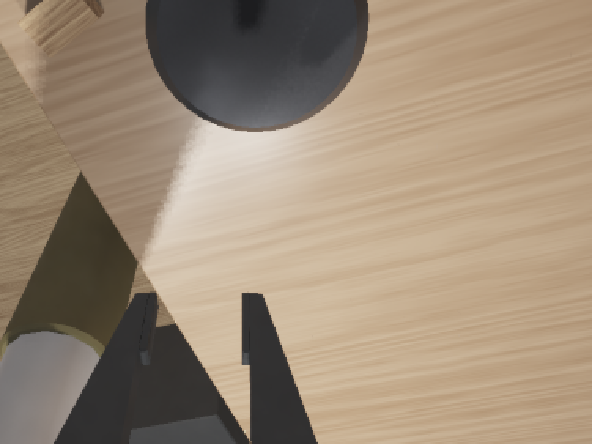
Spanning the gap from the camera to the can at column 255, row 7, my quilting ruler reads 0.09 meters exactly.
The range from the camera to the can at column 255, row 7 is 0.09 meters.
